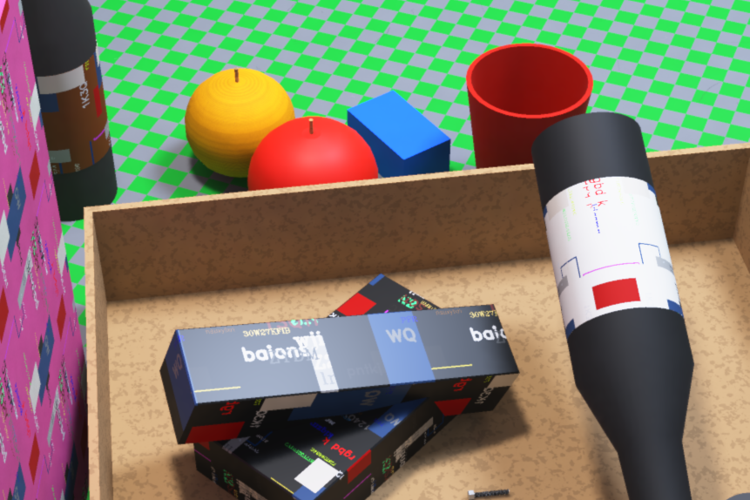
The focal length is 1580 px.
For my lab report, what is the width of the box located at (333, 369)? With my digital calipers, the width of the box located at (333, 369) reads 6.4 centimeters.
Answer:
6.4 centimeters.
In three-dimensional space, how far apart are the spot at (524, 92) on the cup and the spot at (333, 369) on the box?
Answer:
35.5 centimeters.
